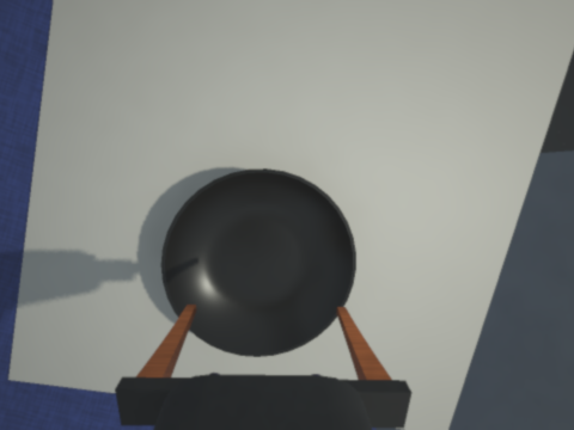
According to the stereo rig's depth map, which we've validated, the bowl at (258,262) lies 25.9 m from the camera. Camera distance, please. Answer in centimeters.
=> I think there's been a mix-up: it looks like 25.9 cm, not 25.9 m.
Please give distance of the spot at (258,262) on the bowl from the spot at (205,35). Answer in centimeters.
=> 19.7 cm
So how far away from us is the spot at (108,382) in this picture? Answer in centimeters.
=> 26 cm
